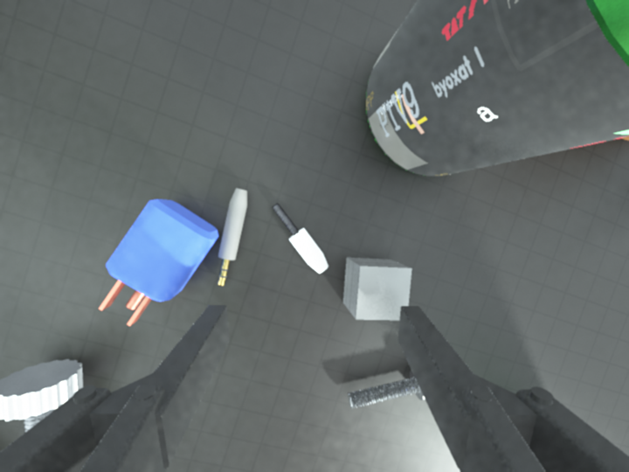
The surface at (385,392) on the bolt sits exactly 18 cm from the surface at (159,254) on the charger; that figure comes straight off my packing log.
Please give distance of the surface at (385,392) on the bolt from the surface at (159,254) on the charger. 18 cm
